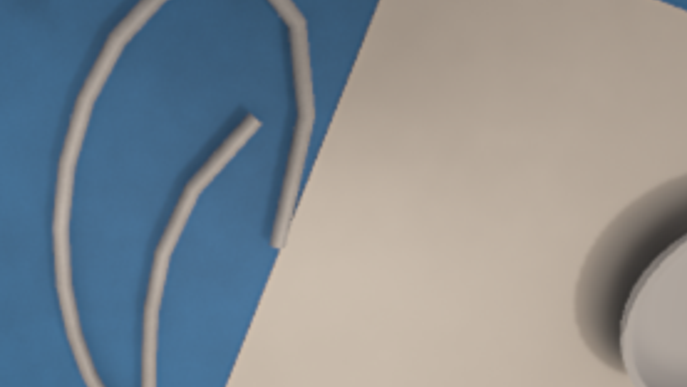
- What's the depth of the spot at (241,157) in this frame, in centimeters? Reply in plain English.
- It's roughly 19.8 centimetres from the lens.
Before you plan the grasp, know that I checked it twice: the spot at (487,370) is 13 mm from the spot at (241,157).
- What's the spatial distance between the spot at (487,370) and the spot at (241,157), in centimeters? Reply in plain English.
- 13 mm can't be right. It looks like about 12.7 centimetres.
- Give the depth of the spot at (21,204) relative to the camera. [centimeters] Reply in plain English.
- The depth is 18 centimetres.
